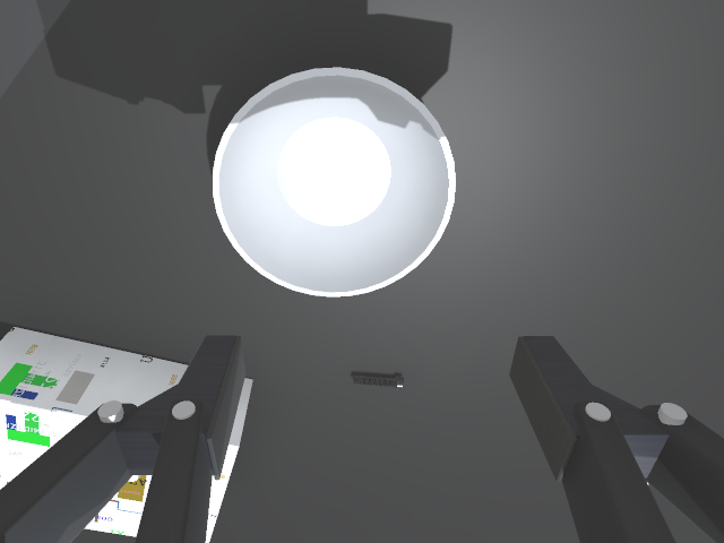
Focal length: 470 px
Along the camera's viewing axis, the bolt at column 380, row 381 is 31.4 cm out.
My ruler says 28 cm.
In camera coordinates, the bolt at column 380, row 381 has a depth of 28 cm.
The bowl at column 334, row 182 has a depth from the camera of 21.5 cm.
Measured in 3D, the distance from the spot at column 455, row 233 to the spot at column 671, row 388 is 18.3 cm.
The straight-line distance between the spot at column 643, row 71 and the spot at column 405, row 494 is 30.2 cm.
